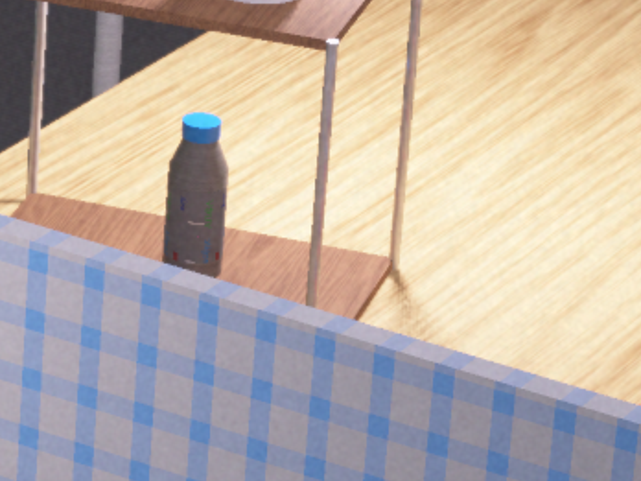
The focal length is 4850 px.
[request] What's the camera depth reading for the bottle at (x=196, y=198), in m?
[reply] 3.69 m
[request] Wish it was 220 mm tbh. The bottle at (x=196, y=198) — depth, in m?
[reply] 3.69 m
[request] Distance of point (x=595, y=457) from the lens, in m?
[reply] 2.54 m
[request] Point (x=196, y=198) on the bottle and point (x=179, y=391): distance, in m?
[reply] 1.05 m
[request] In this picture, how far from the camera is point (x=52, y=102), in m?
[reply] 6.35 m
